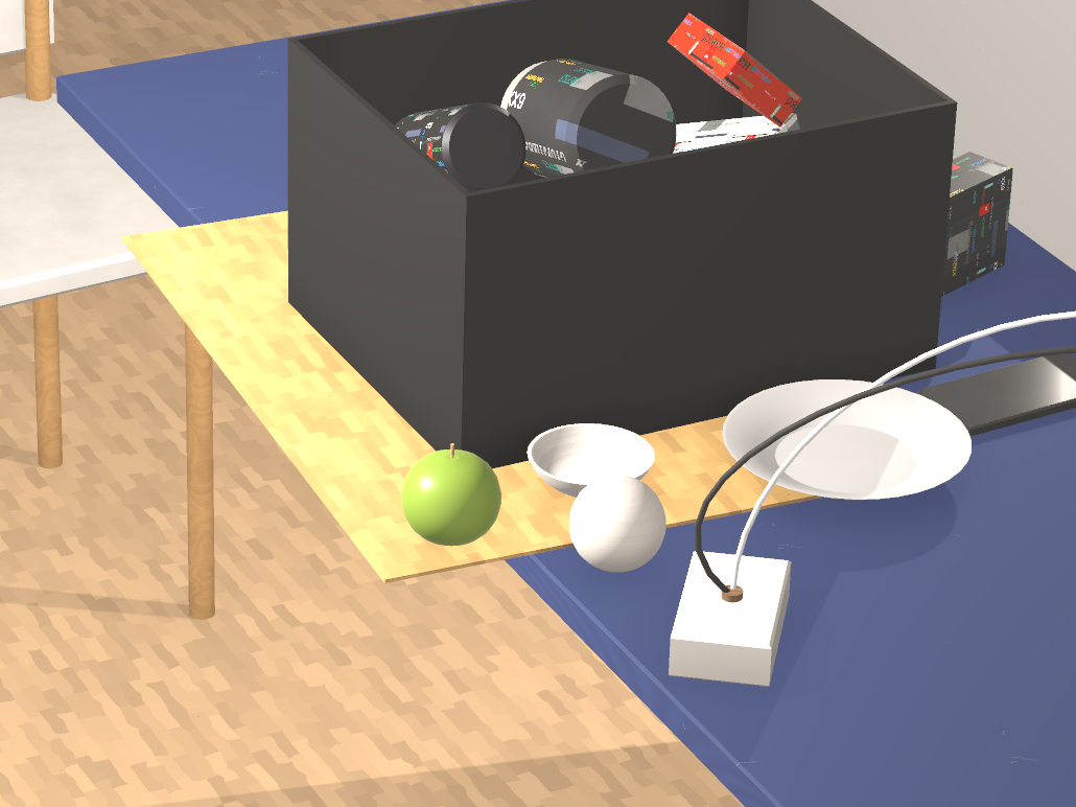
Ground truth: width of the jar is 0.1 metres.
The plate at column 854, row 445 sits 2.7 metres from the camera.
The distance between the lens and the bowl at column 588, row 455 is 2.6 metres.
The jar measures 0.1 metres across.
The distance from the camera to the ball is 2.5 metres.
